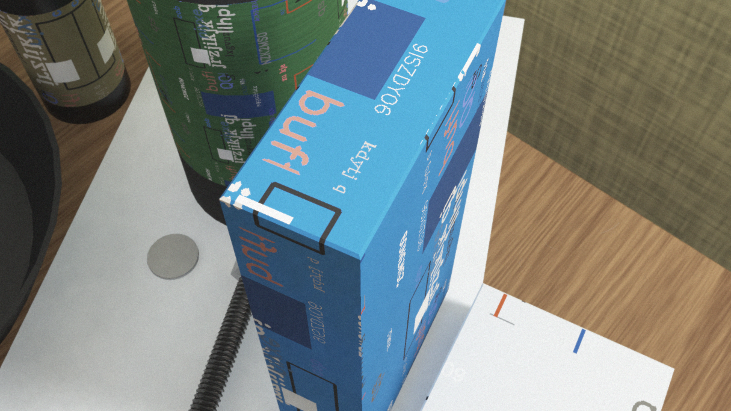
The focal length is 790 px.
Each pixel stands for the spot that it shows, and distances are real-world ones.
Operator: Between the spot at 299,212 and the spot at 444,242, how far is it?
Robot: That's roughly 0.128m.
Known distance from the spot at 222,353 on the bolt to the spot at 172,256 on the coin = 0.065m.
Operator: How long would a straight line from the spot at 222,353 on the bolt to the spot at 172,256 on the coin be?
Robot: 0.065m, going by the figure you gave.
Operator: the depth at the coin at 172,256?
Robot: The depth is 0.394m.
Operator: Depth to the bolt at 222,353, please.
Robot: The camera is 0.354m from the bolt at 222,353.
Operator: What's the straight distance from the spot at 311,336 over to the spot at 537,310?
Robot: 0.147m
